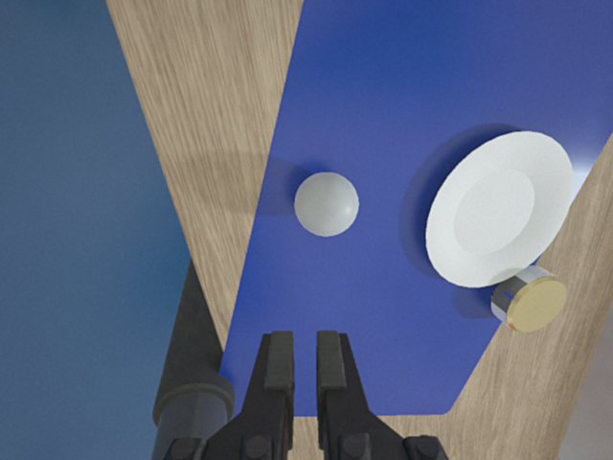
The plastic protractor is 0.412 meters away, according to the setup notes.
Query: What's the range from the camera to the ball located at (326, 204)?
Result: Relative to the camera, the ball located at (326, 204) sits at a depth of 0.252 meters.
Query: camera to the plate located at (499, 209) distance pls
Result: The plate located at (499, 209) sits 0.356 meters from the camera.
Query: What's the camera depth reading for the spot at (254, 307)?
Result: The range from the camera to the spot at (254, 307) is 0.341 meters.
